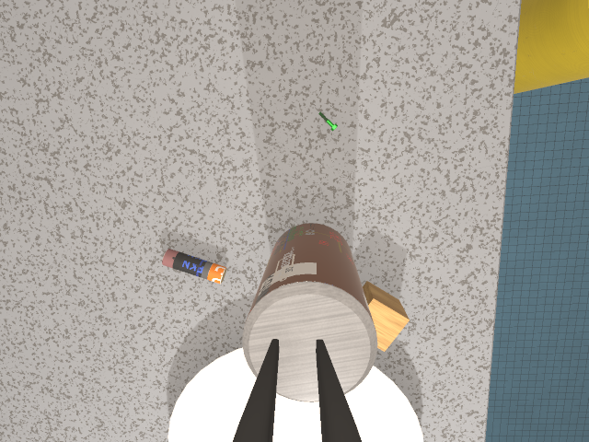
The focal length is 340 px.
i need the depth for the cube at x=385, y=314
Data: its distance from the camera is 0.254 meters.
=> 0.254 meters
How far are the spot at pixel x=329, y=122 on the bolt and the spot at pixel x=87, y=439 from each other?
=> roughly 0.382 meters
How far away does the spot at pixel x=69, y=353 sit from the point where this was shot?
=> roughly 0.317 meters
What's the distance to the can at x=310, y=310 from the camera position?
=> roughly 0.158 meters
